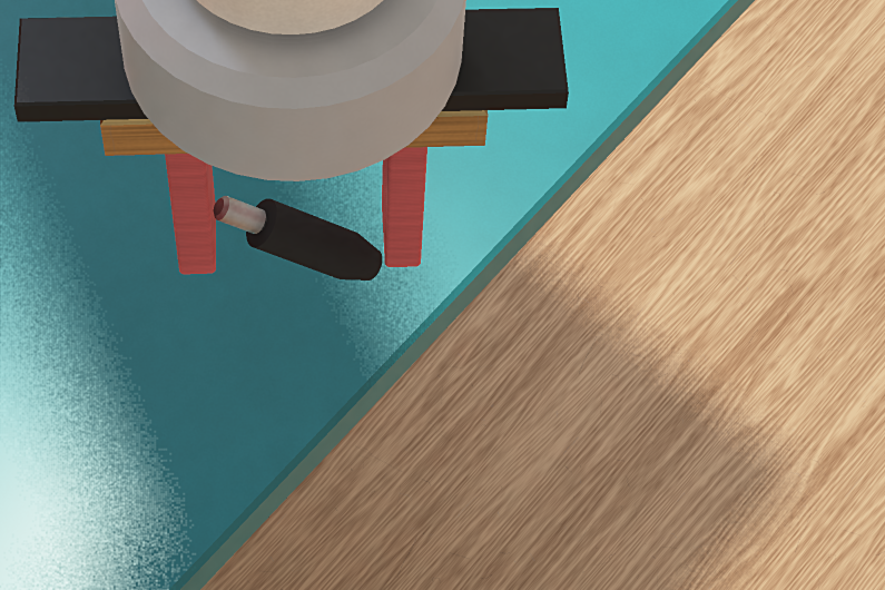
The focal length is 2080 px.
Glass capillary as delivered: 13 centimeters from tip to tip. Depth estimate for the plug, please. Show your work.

True size: about 1.1 cm
Edge pixels: (288, 259), (306, 212)
Size in pixels = sqrt((306 - 288)^2 + (259 - 212)^2) = 50 px
Depth = focal length * true size / size in pixels = 2080 * 1.1 / 50 = 45.8 cm
